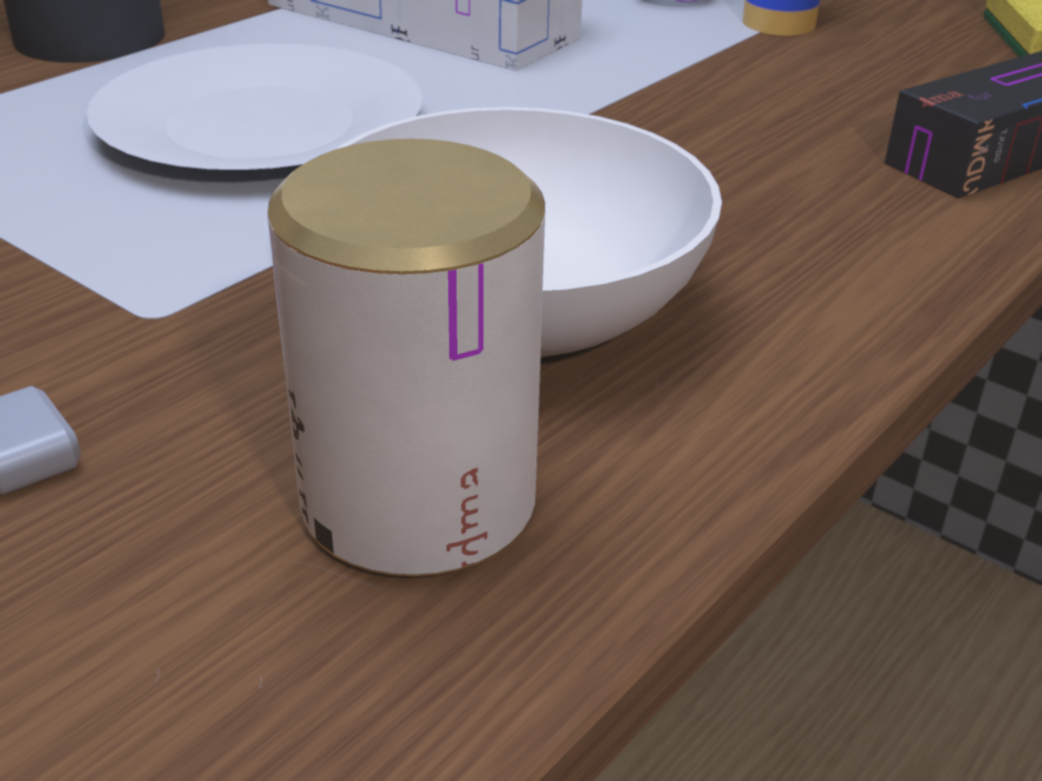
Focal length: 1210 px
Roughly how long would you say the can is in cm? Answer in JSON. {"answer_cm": 12.5}
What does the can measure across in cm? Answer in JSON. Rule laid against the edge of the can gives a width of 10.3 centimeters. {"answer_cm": 10.3}
